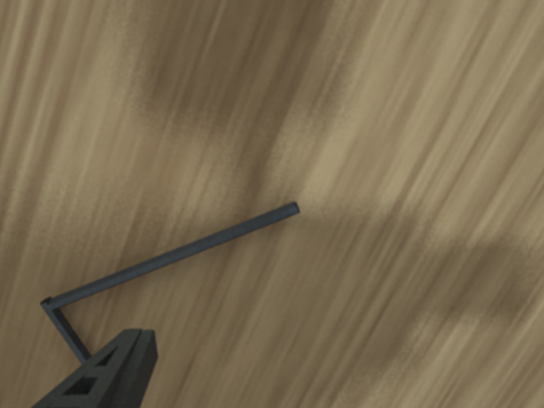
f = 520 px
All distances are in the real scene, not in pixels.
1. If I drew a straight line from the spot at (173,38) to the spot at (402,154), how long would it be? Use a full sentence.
Between the spot at (173,38) and the spot at (402,154), the distance is 6.2 cm.
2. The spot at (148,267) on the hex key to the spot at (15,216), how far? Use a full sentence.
In the real scene, the spot at (148,267) on the hex key and the spot at (15,216) are separated by 3.6 cm, point to point.
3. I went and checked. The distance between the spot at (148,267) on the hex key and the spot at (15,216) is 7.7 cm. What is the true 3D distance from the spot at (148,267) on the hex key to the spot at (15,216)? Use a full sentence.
The direct distance between the spot at (148,267) on the hex key and the spot at (15,216) works out to 7.7 cm.
